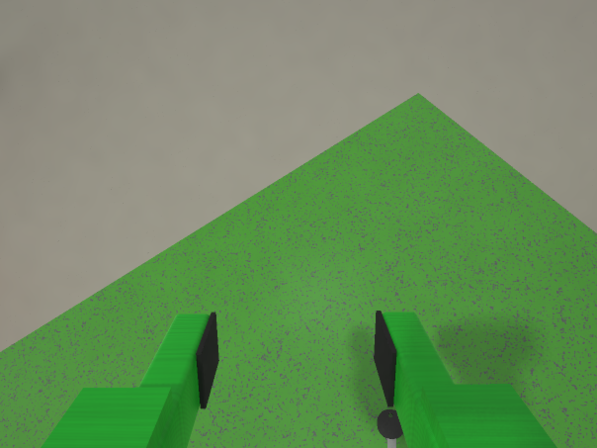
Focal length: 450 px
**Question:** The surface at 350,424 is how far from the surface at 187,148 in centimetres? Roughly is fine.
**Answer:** about 163 cm

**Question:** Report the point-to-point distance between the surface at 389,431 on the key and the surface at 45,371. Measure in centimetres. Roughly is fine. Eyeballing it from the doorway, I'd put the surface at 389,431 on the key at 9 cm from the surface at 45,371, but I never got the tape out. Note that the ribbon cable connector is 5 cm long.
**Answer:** about 37 cm

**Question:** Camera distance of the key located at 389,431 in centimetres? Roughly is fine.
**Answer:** about 41 cm

